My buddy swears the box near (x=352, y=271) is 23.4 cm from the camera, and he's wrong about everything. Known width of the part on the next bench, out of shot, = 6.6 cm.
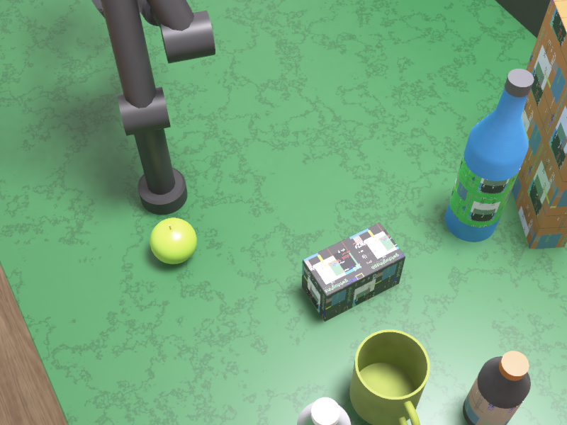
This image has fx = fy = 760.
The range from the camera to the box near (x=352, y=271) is 100.1 cm.
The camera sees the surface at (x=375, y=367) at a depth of 100.1 cm.
